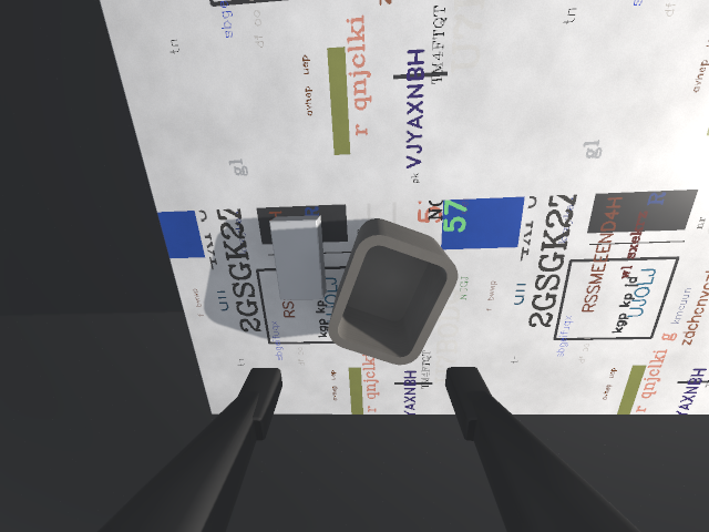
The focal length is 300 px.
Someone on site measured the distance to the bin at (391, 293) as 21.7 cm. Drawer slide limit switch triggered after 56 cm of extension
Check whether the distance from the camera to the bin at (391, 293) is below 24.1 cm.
yes
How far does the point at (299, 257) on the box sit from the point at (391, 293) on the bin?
7 cm
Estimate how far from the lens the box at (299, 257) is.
19.6 cm
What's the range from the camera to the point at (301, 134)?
18.6 cm
